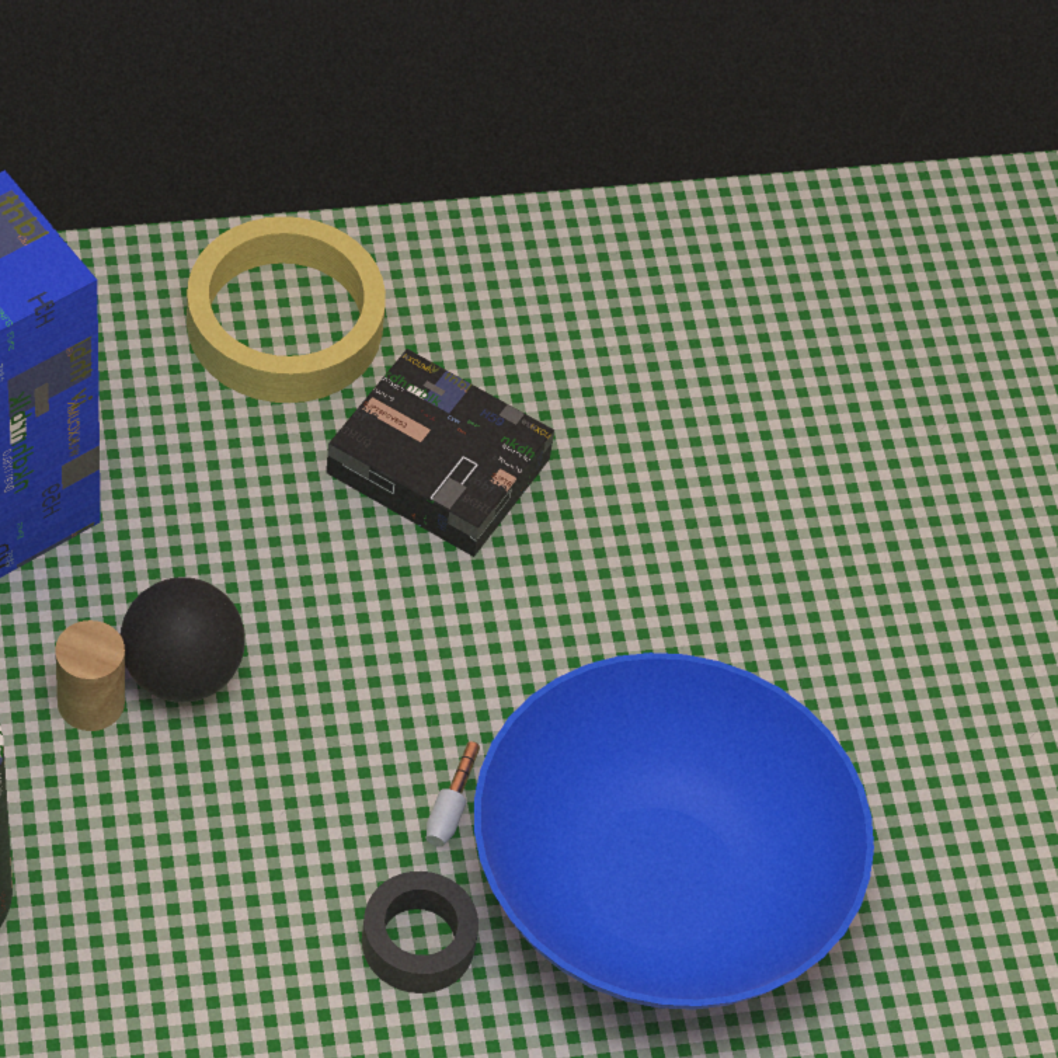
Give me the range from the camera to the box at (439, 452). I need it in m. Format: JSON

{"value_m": 1.6}

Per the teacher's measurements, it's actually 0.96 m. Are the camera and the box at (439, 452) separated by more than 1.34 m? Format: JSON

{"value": false}

